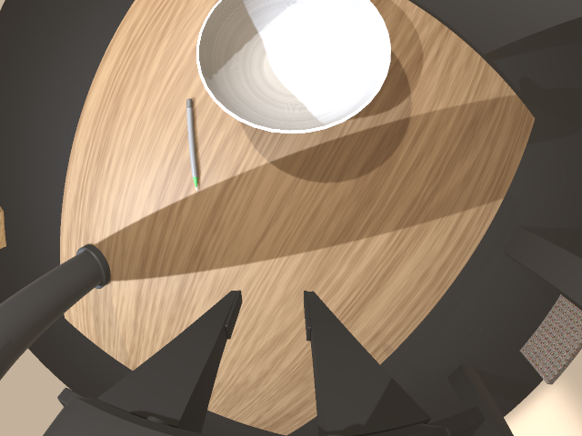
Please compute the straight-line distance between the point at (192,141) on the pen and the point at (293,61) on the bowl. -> 16.8 centimetres.
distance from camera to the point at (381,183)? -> 30.8 centimetres.
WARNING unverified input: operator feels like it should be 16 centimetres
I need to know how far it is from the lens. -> 30.8 centimetres.
